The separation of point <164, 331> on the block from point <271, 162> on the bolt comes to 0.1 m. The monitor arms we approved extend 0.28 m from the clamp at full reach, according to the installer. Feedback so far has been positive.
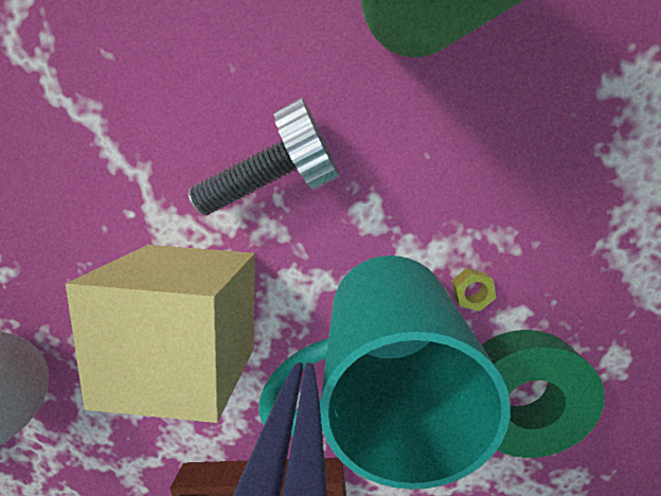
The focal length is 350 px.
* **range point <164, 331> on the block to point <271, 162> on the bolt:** 0.1 m
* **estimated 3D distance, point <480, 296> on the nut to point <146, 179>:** 0.23 m
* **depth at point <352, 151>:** 0.21 m
